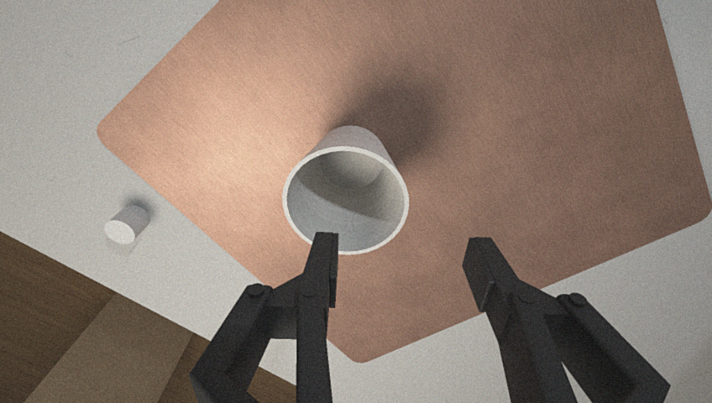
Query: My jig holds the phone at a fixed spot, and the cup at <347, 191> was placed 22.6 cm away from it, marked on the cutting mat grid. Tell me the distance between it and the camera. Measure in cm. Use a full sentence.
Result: The camera sees the cup at <347, 191> at a depth of 22.6 cm.
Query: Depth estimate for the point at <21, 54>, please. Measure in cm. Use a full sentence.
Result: The point at <21, 54> has a depth from the camera of 19.7 cm.
